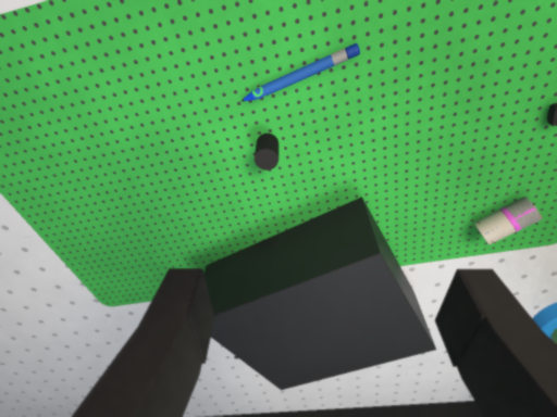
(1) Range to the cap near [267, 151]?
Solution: 26.3 cm
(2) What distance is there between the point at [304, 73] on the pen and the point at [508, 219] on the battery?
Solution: 23.9 cm
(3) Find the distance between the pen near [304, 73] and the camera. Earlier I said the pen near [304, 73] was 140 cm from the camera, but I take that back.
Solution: 24.5 cm
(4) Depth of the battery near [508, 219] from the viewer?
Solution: 31.5 cm
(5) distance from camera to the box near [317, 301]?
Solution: 30.2 cm
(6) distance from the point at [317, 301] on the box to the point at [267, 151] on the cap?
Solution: 14.3 cm
